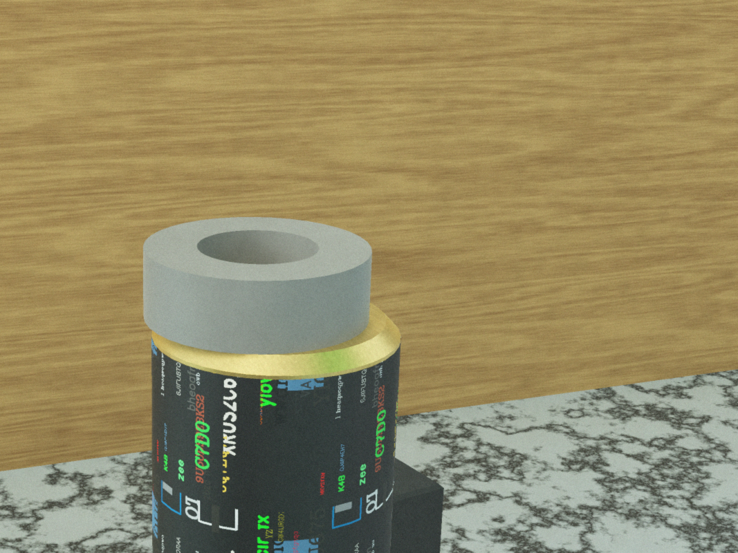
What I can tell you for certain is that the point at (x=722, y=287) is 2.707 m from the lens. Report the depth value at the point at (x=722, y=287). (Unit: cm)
270.7

